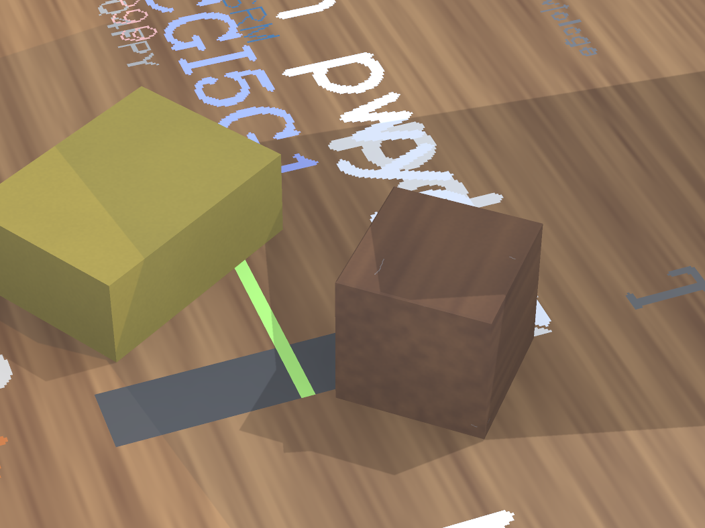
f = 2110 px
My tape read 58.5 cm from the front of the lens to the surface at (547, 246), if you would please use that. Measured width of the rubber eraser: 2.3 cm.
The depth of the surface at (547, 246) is 58.5 cm.
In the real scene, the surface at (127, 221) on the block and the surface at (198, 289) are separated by 3 cm, point to point.
